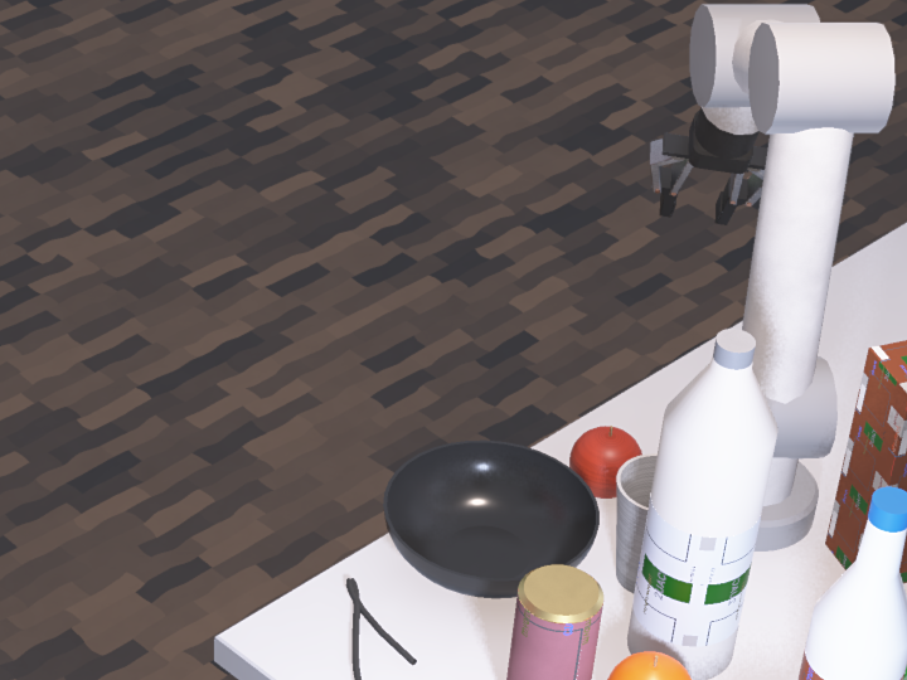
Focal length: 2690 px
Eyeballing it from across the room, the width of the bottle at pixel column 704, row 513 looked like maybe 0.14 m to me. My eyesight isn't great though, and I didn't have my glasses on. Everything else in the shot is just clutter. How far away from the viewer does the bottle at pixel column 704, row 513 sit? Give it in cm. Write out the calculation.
Real size ~ 8.4 cm
Opposite edges: (652, 492), (759, 514)
Size in the image = sqrt((759 - 652)**2 + (514 - 492)**2) = 109 px
Distance = focal length * real size / size in the image = 2690 * 8.4 / 109 = 207.3 cm
